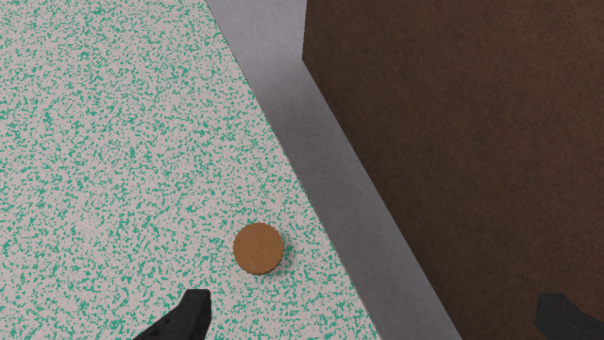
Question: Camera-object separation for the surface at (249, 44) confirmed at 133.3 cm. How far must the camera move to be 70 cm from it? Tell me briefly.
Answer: Going by the figure you gave, it's 63.3 cm.

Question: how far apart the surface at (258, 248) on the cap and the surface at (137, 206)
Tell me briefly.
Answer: 13.3 cm

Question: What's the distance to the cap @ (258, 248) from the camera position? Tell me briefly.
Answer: 41.4 cm from the camera.

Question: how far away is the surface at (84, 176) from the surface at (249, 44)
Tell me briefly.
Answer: I get 96.7 cm.

